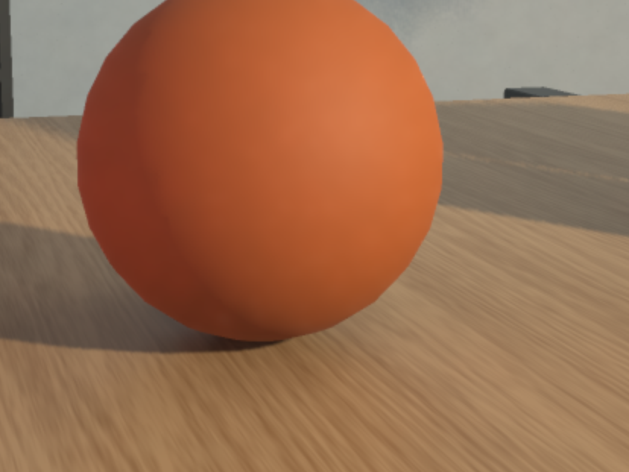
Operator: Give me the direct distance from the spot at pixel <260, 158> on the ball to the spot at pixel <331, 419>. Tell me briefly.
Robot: Roughly 1.7 inches in a straight line.
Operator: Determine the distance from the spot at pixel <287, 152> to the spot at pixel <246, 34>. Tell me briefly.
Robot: Around 0.8 inches, point to point.
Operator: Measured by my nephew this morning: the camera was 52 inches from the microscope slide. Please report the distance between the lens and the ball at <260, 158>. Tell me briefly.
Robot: I'd say 7.2 inches.
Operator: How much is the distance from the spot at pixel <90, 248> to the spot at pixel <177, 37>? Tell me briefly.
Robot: About 4 inches, straight-line.
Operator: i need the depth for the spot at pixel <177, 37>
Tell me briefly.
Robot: Somewhere near 7.5 inches.
